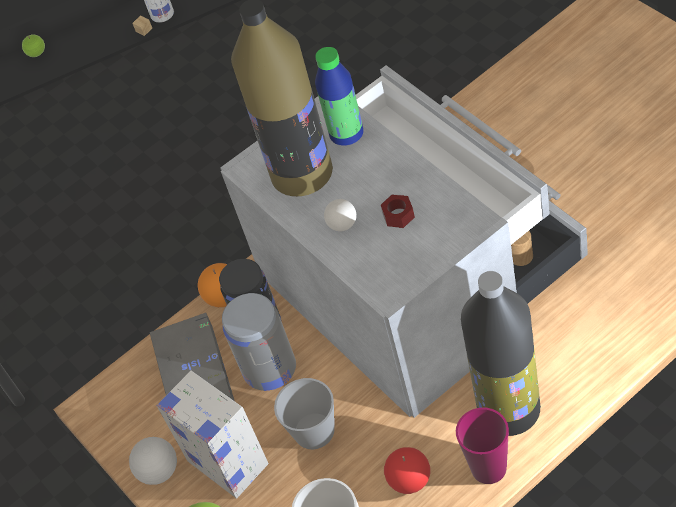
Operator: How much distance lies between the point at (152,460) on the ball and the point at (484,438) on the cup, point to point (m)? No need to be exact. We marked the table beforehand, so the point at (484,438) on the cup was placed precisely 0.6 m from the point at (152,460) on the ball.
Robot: 0.6 m
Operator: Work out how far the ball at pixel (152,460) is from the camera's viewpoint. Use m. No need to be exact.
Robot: about 2.5 m
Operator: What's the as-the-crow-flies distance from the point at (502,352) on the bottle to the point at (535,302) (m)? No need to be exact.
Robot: about 0.4 m
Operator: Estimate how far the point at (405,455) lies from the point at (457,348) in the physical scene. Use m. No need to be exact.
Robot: about 0.2 m
